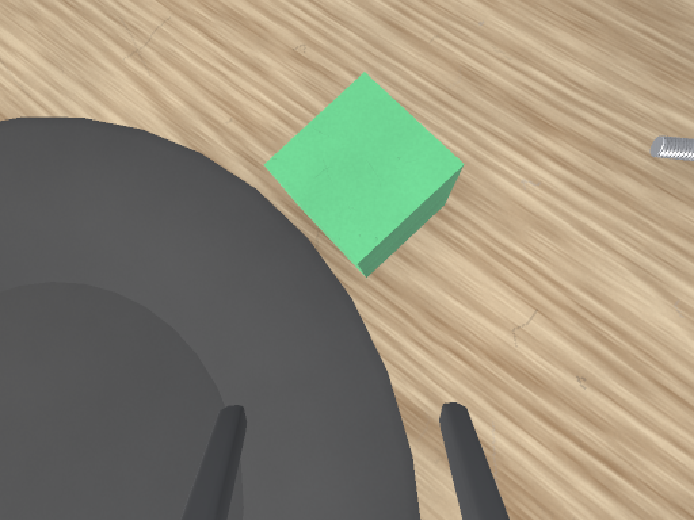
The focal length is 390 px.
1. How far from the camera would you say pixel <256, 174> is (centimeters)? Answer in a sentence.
The range from the camera to pixel <256, 174> is 13 centimetres.
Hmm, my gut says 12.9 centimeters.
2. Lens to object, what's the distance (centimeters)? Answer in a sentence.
The scene depth at pixel <256, 174> is 13 centimetres.
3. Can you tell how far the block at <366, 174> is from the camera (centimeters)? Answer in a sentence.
The block at <366, 174> sits 9.1 centimetres from the camera.
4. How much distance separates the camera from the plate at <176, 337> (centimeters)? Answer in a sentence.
The z-distance from the camera to the plate at <176, 337> is 12.1 centimetres.
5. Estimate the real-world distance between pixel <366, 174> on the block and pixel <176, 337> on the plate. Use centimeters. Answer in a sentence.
The distance from pixel <366, 174> on the block to pixel <176, 337> on the plate is 7.9 centimetres.
